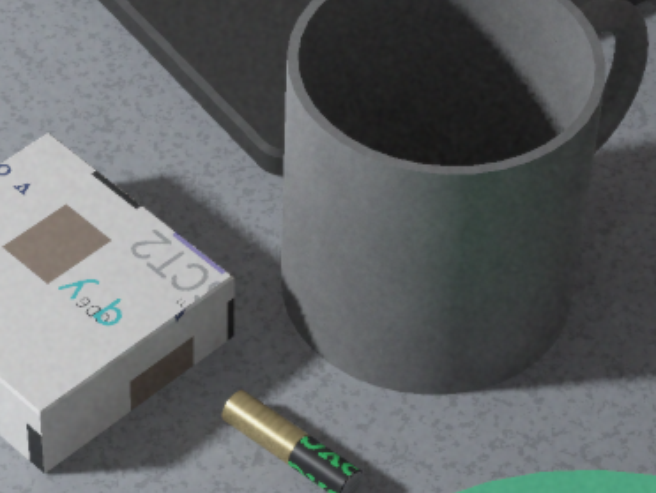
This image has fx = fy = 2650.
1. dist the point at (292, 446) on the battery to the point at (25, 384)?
around 7.7 cm
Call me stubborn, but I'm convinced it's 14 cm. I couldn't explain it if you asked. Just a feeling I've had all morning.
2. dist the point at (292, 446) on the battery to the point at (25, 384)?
around 7.7 cm
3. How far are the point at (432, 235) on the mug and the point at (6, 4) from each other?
around 22.1 cm
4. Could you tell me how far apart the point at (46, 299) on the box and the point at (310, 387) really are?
around 8.1 cm
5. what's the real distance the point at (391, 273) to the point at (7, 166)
around 12.9 cm
